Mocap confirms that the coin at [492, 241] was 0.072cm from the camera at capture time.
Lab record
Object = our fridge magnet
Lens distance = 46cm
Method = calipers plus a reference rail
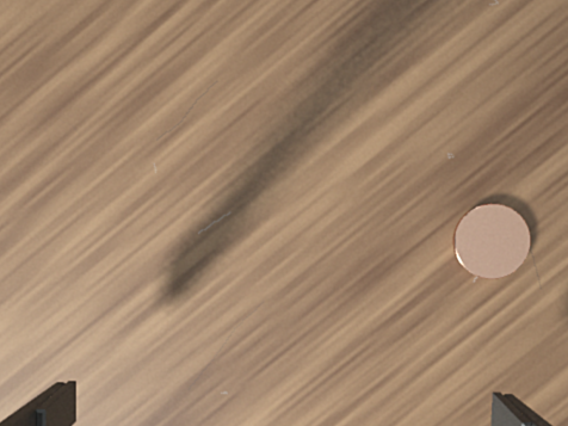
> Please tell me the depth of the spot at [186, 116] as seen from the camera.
Close to 15cm.
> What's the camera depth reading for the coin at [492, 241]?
That 0.072cm doesn't fit this picture. I'd estimate 14.9cm.
